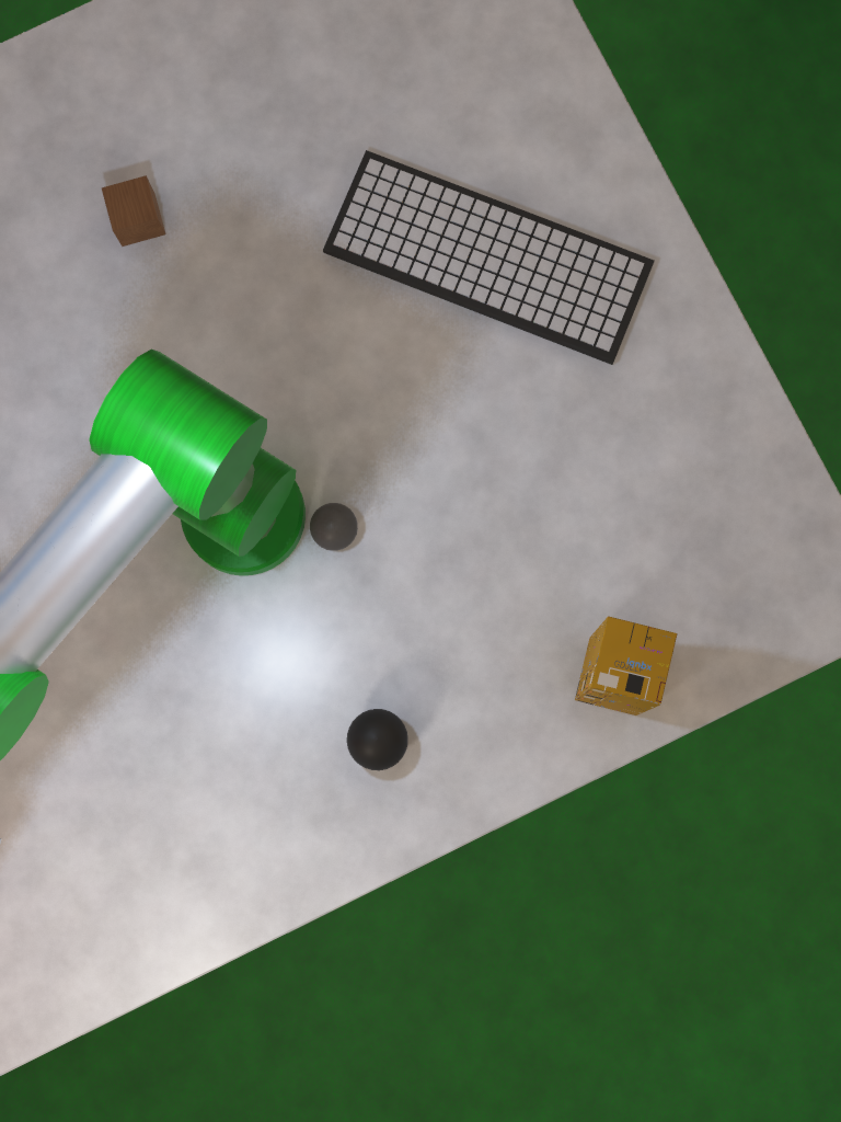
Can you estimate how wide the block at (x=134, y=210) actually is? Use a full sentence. The block at (x=134, y=210) measures 5 centimeters across.
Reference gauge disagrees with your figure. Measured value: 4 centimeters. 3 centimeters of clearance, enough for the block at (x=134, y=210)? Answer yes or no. No.
